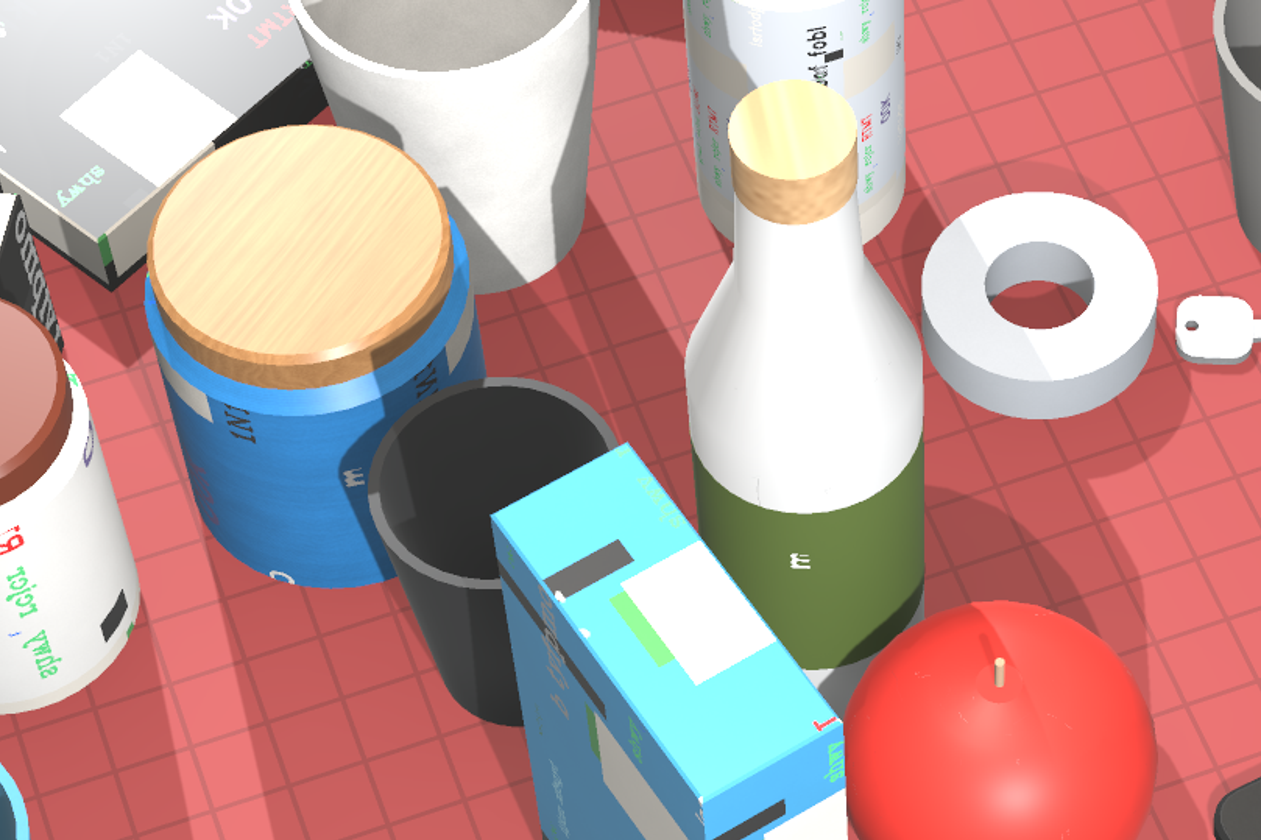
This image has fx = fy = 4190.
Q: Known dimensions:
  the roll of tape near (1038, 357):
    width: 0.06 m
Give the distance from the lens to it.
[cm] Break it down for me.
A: Actual size ≈ 6.0 cm (given)
Endpoints: (921, 305), (1155, 305)
Apparent size = 1155 - 921 = 234 px
Depth = focal length * actual size / apparent size = 4190 * 6.0 / 234 = 107.4 cm
